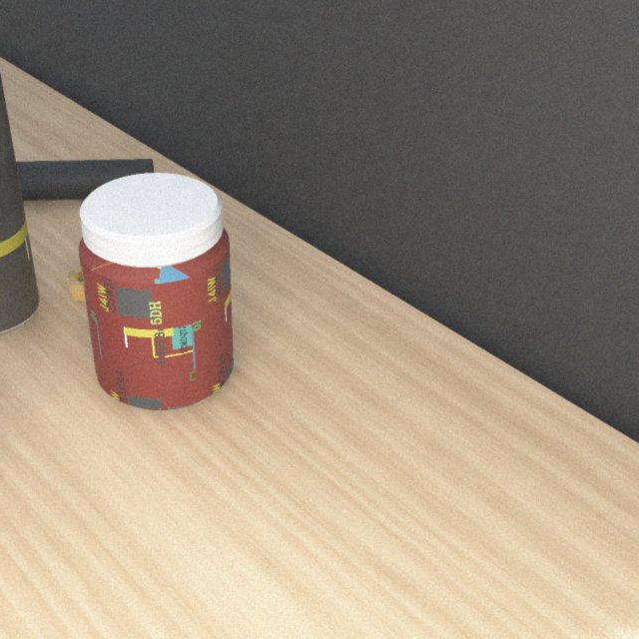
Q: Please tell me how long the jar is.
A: 10.7 centimetres
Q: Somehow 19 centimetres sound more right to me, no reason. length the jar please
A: 10.7 centimetres
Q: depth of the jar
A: 39.7 centimetres
